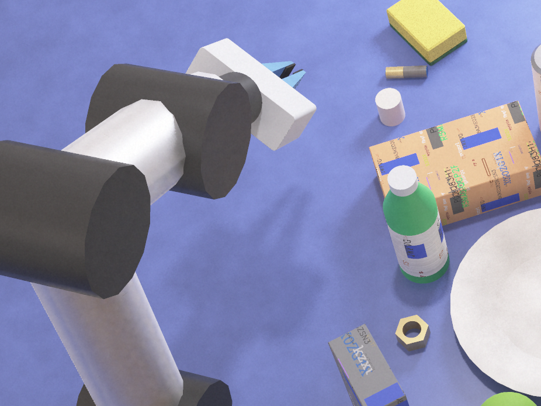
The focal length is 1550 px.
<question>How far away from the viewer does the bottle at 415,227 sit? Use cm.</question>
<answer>162.5 cm</answer>
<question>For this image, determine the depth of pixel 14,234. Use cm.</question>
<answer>119.5 cm</answer>
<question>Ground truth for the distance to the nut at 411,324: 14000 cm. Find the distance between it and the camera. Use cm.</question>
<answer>14000 cm can't be right. It looks like about 168.7 cm.</answer>
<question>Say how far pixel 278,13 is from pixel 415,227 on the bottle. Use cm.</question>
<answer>46.7 cm</answer>
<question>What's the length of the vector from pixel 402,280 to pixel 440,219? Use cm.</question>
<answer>8.2 cm</answer>
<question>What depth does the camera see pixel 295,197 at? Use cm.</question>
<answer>182.2 cm</answer>
